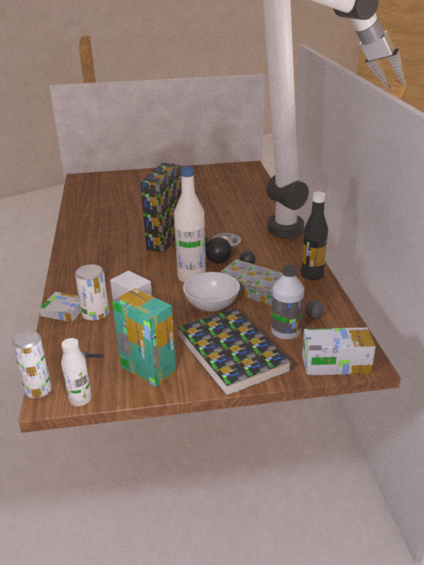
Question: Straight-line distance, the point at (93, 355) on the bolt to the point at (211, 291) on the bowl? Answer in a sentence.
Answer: From the point at (93, 355) on the bolt to the point at (211, 291) on the bowl it is 357mm.

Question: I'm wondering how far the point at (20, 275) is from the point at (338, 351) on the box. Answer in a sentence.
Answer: Going straight from the point at (338, 351) on the box to the point at (20, 275) covers 2092mm.

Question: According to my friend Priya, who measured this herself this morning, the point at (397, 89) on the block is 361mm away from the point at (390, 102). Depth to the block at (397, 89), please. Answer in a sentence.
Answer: The camera sees the block at (397, 89) at a depth of 1653mm.

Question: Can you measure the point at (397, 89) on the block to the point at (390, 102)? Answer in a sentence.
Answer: The 3D distance between the point at (397, 89) on the block and the point at (390, 102) comes to 361mm.

